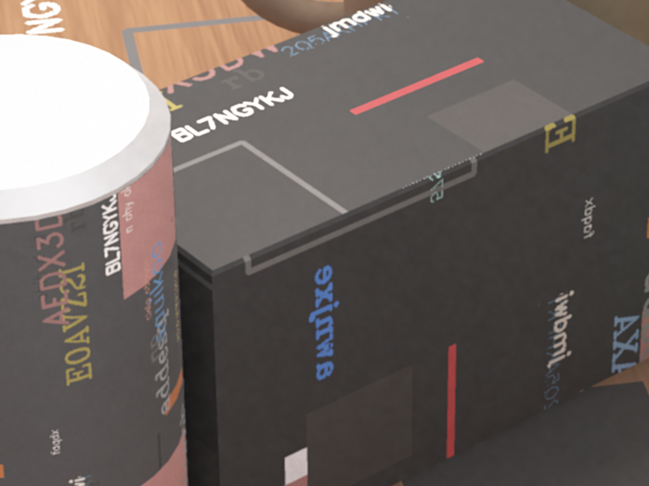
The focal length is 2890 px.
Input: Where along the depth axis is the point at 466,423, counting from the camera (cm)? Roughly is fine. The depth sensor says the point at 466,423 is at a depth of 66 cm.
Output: 66 cm
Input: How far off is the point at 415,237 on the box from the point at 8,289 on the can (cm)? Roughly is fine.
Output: About 11 cm
